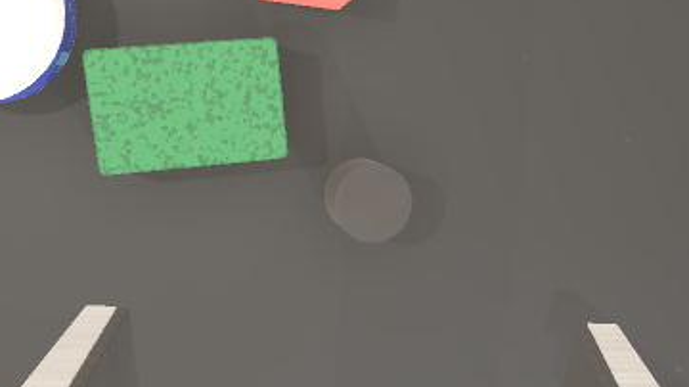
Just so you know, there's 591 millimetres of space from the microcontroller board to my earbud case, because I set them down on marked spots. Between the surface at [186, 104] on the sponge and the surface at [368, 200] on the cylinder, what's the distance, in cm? roughly 9.8 centimeters
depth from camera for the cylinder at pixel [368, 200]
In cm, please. roughly 35.9 centimeters
